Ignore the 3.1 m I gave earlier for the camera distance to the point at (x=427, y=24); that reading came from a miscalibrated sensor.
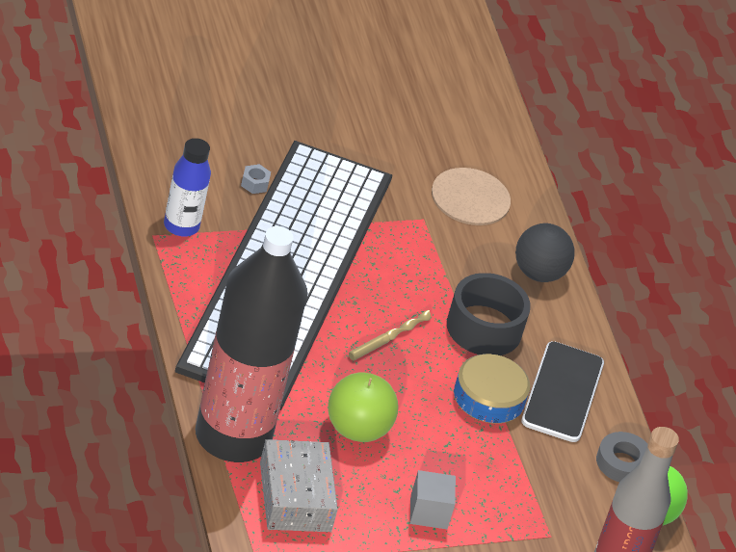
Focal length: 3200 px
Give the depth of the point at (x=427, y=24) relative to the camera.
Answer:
4.19 m
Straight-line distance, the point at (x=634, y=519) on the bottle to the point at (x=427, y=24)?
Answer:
0.97 m
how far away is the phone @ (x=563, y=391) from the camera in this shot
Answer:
3.74 m
